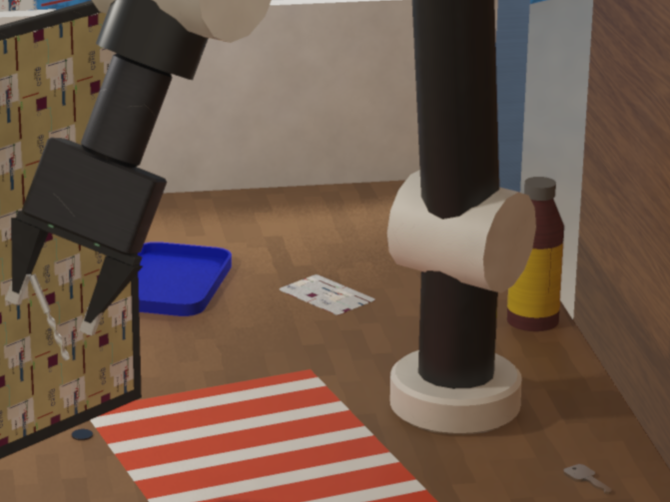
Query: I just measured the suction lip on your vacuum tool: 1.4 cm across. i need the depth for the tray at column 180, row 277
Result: 226 cm
